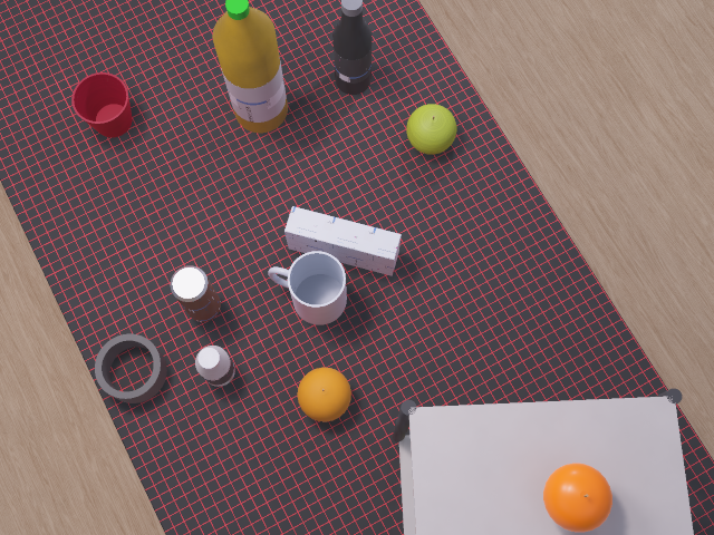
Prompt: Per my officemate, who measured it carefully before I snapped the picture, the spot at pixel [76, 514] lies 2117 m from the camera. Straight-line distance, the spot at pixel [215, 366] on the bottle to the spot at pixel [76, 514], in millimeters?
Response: They're about 1013 millimeters apart.

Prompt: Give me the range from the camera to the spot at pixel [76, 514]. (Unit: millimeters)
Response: That 2117 m doesn't fit this picture. I'd estimate 2117 millimeters.

